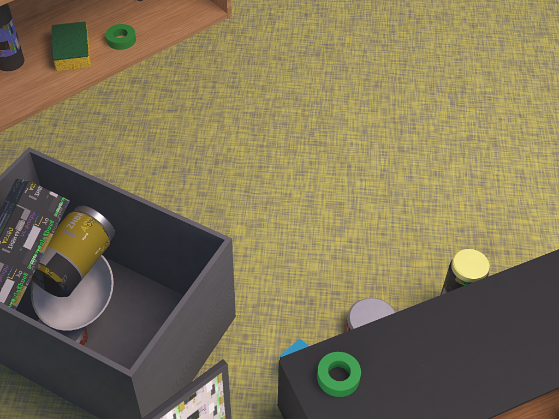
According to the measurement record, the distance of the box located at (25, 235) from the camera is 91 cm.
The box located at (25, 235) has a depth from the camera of 91 cm.
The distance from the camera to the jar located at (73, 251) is 96.3 cm.
